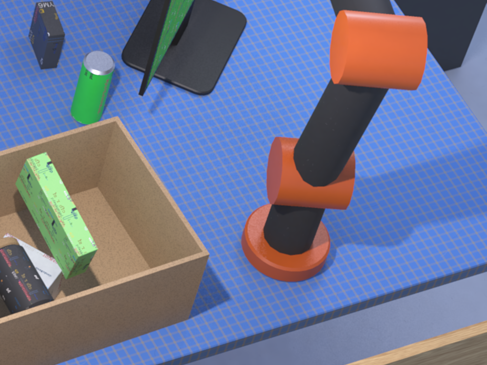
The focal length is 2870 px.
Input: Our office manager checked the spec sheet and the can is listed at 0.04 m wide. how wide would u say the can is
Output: 0.04 m
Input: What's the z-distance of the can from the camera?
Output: 3.63 m
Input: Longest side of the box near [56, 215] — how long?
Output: 0.15 m
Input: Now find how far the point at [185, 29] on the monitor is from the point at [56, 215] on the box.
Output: 0.5 m
